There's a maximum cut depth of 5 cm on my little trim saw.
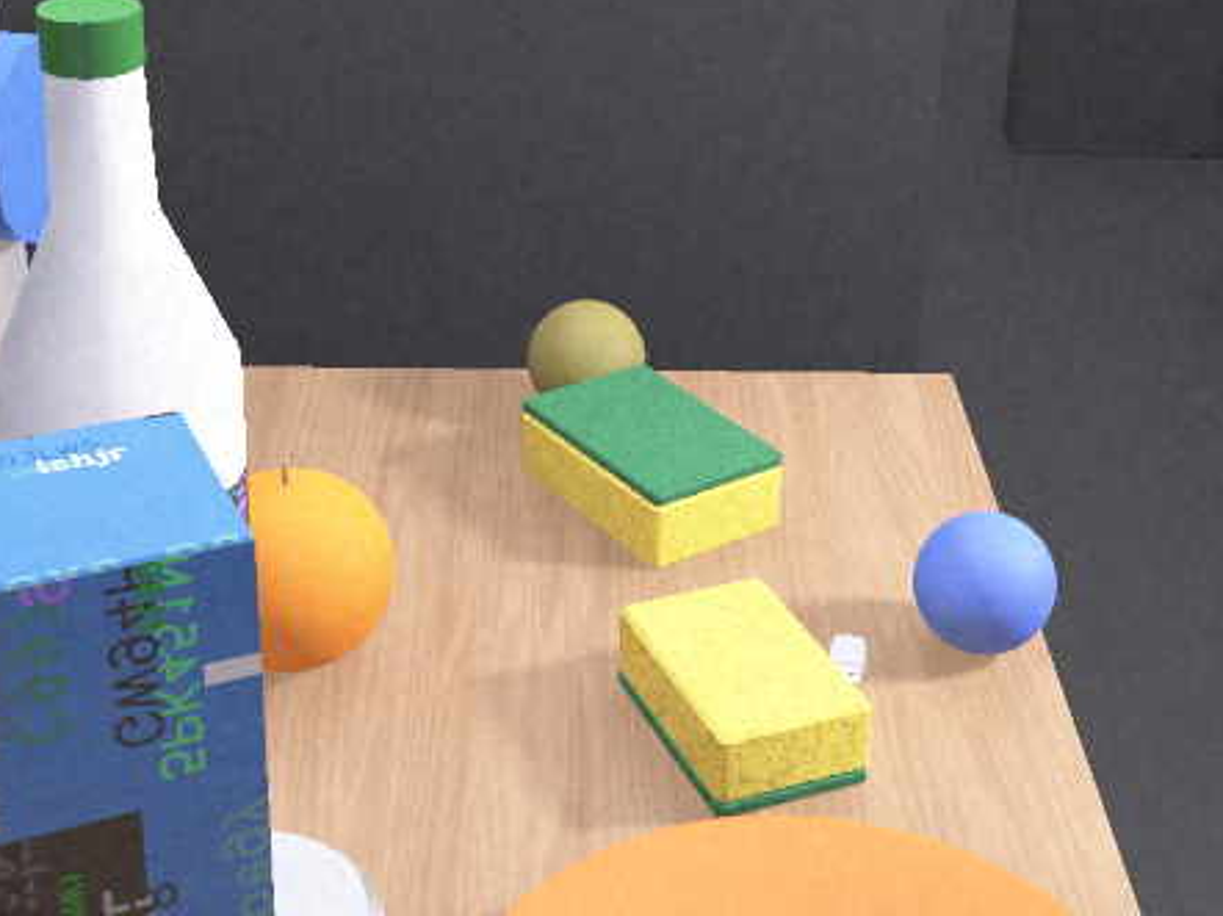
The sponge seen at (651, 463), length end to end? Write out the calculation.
Distance: about 96.8 cm
Edge pixels: (543, 394), (752, 533)
Apparent span = sqrt((752 - 543)^2 + (533 - 394)^2) = 251 px
Focal length: about 2180 px
Physical span = distance * apparent span / focal length = 96.8 * 251 / 2180 = 11.1 cm
